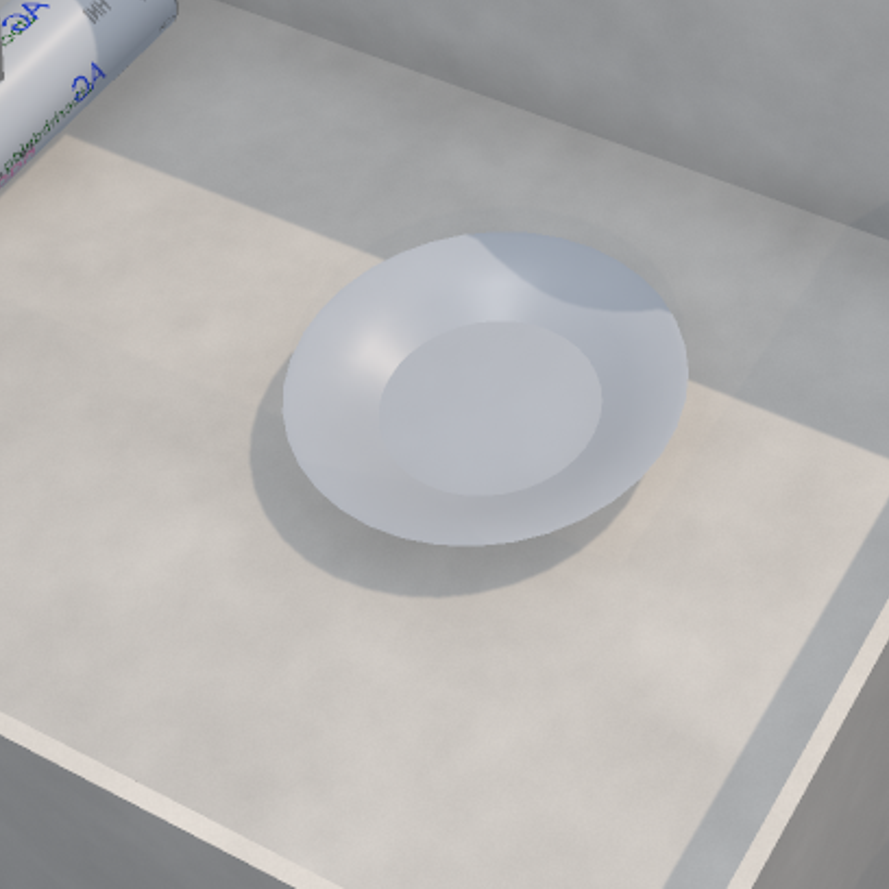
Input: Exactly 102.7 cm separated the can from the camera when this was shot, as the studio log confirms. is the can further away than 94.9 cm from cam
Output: Yes
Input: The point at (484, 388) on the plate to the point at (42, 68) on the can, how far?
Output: About 27.6 cm
